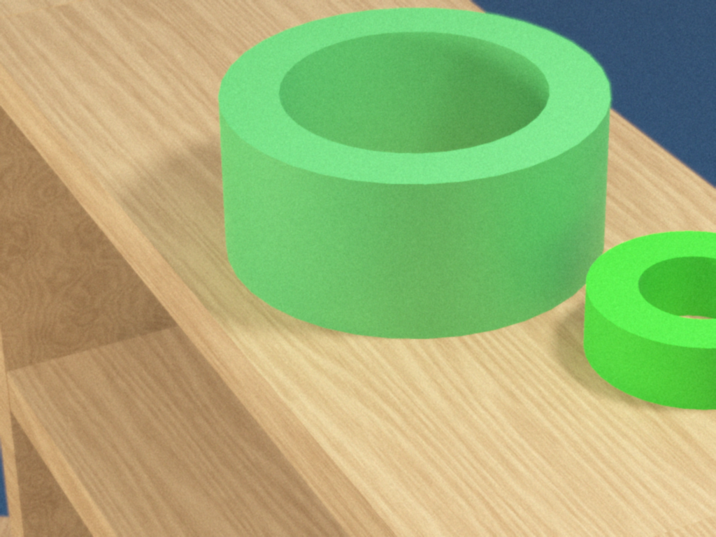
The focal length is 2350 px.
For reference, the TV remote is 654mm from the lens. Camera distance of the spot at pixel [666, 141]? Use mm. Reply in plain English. That's 2904mm.
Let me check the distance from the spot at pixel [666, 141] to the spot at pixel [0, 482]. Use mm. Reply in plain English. It comes to 1009mm.
